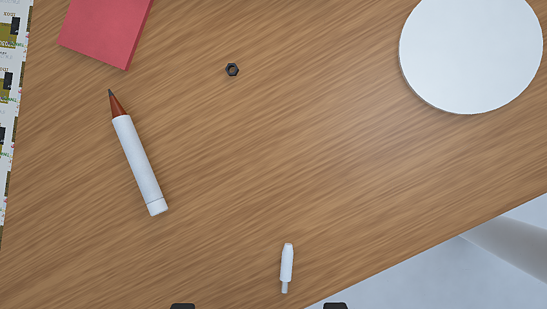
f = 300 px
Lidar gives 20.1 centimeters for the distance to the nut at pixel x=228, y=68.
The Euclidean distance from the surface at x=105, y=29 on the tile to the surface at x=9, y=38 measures 8 centimeters.
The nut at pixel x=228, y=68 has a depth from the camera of 20.1 centimeters.
